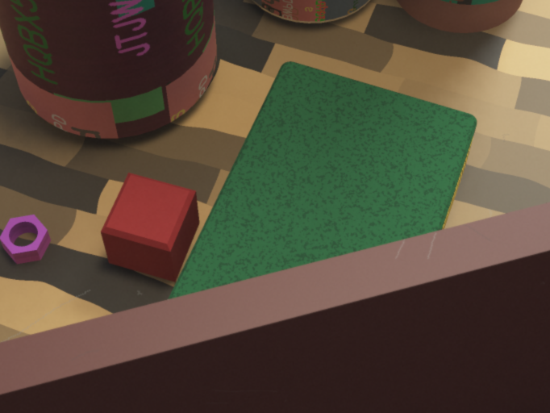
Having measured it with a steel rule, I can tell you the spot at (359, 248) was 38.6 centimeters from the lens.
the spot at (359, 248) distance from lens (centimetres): 38.6
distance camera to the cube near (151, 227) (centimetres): 39.5
